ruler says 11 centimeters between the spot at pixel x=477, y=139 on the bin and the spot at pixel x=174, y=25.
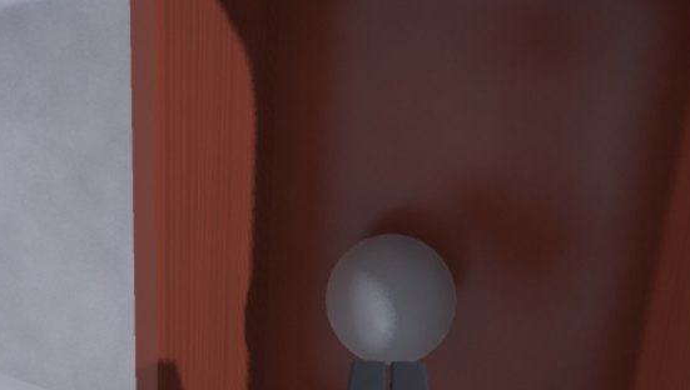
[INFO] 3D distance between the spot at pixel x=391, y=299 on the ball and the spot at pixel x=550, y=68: 9.4 centimeters
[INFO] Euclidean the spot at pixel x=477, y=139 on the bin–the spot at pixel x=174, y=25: 11 centimeters
